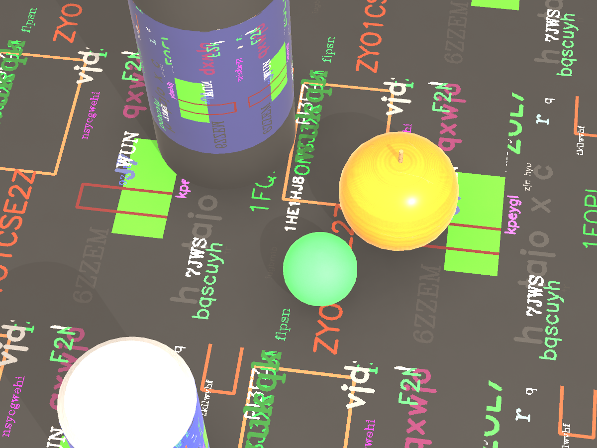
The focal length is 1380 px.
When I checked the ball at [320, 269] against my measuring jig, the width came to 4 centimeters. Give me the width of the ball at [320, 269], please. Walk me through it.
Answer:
Physical size = 4.0 cm, as given
No estimate is needed, so the answer is 4.0 cm.
